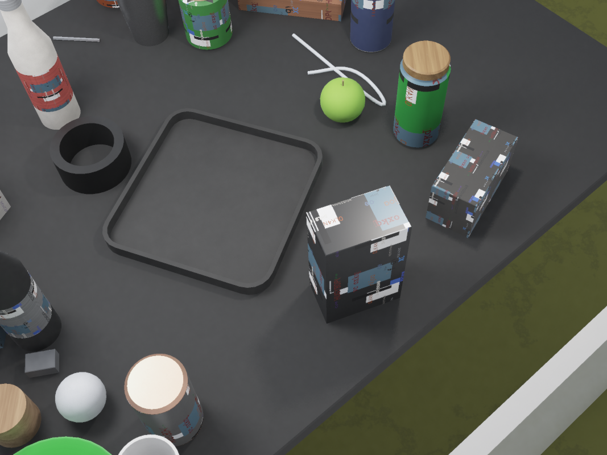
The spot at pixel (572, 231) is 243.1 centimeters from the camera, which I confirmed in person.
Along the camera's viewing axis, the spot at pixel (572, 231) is 243.1 centimeters out.
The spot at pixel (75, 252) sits 138.2 centimeters from the camera.
